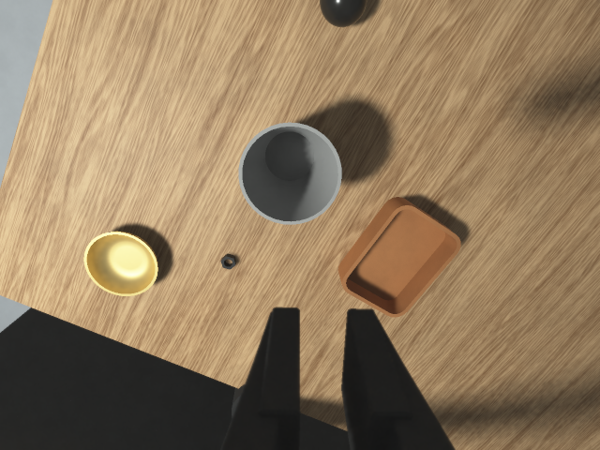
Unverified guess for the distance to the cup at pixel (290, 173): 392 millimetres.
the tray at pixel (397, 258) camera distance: 427 millimetres
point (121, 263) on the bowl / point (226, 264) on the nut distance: 126 millimetres
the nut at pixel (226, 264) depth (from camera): 421 millimetres
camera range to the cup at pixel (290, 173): 386 millimetres
